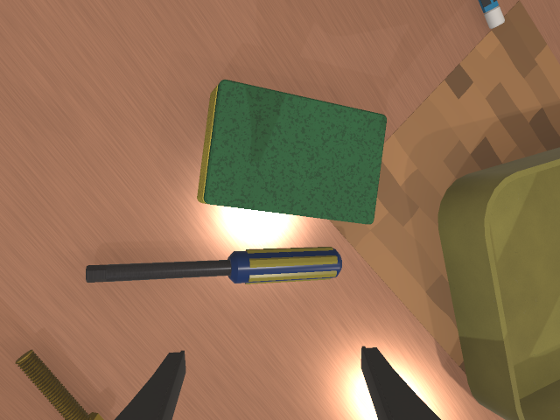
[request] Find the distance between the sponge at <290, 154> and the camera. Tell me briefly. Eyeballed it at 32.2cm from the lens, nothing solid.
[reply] Somewhere near 24.9cm.
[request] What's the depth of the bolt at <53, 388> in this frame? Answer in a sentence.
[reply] That's 23.3cm.
